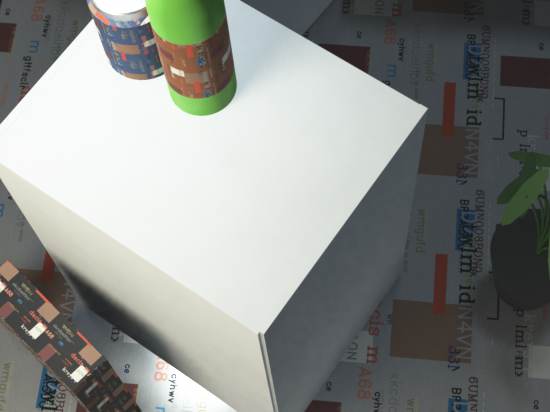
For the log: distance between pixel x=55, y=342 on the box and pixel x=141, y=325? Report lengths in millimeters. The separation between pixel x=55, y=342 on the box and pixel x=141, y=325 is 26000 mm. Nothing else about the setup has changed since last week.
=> It looks closer to 165 mm, so I'd double-check that 26000 mm.
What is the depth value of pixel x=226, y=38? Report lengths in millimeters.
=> Approximately 1162 mm.
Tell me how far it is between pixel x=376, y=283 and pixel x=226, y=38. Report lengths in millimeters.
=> Just about 550 mm.
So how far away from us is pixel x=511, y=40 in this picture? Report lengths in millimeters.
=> That's 1887 mm.
